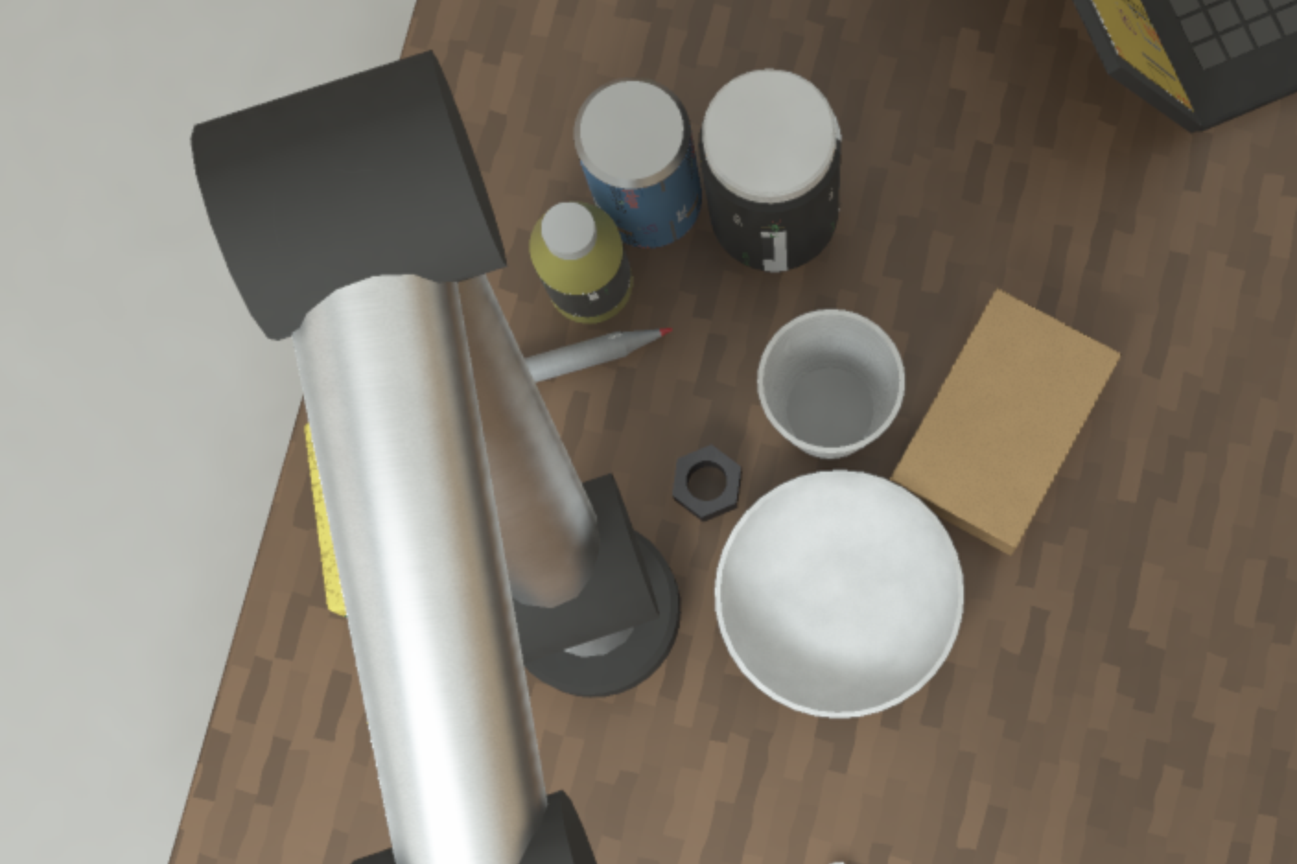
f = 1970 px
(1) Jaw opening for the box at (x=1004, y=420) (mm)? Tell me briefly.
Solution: 83mm, roughly.
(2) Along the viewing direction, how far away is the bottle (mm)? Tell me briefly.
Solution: 1121mm, roughly.
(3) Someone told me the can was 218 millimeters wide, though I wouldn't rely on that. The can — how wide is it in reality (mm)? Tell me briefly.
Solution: Somewhere near 63mm.
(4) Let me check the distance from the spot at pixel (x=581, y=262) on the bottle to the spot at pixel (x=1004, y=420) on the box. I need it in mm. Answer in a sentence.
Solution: I'd say 265mm.
